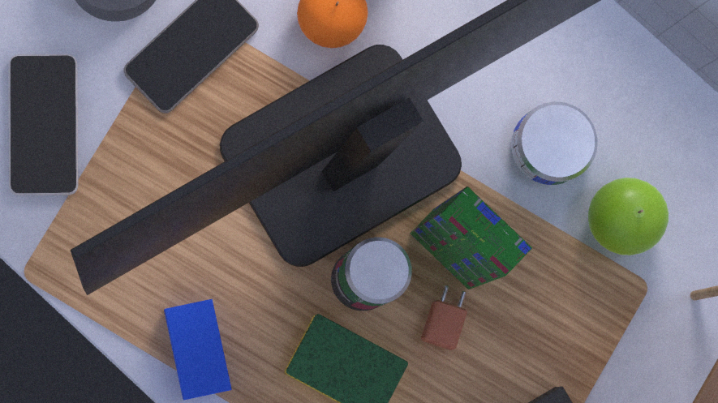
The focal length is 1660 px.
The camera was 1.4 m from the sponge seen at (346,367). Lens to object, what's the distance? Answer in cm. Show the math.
Distance = 140.0 cm (your figure)
So the depth is 140.0 cm.
